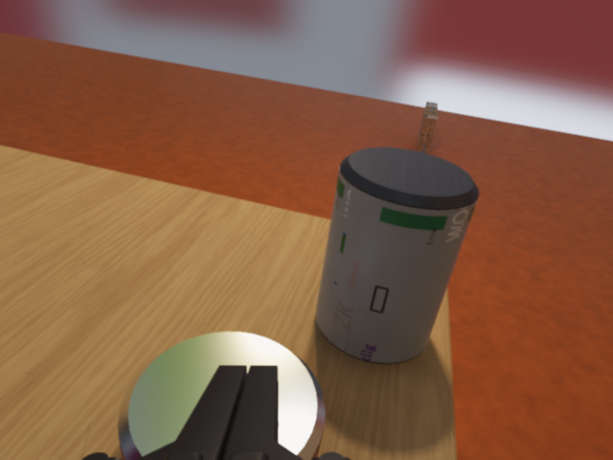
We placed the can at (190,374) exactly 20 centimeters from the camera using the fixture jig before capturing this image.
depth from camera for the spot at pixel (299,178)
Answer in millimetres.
2510 mm.
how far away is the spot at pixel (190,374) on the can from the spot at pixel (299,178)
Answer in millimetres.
It comes to 2338 mm.
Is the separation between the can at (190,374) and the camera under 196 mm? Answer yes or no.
no
